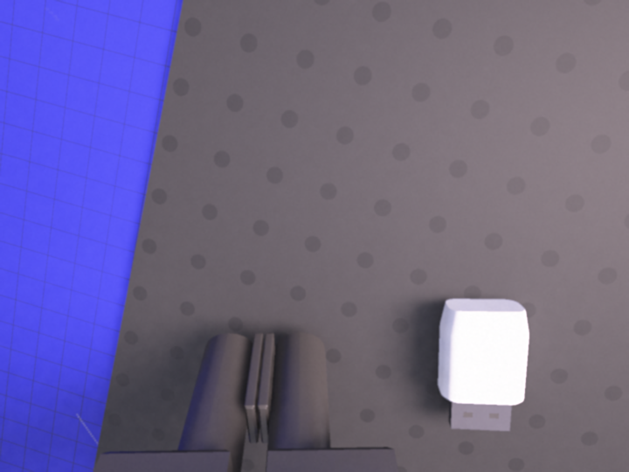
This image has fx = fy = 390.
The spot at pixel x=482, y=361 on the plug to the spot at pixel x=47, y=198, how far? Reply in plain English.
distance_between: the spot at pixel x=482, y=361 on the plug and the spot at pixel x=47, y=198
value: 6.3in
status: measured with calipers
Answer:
The answer is 6.3in.
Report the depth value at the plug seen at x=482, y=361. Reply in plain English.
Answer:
It's 4.8in away.
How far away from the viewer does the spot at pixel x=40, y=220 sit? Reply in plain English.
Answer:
5.7in.
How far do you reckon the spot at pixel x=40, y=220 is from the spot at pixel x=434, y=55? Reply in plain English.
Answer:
I get 5.8in.
